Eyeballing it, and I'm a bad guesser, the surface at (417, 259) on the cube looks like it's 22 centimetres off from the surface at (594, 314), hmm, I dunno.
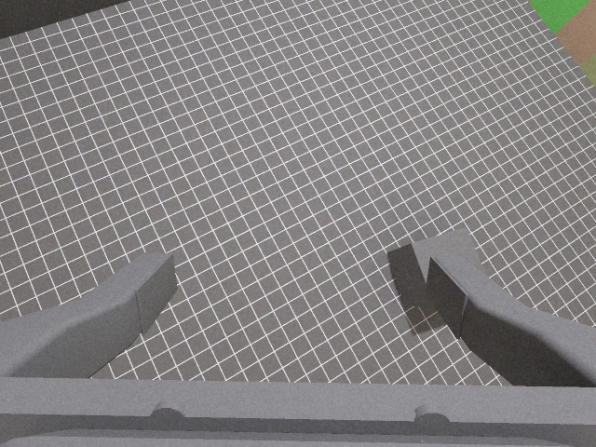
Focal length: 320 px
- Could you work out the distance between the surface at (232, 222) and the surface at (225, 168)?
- 5.2 centimetres
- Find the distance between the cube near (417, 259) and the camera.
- 24.4 centimetres
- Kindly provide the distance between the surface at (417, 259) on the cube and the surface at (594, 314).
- 21 centimetres
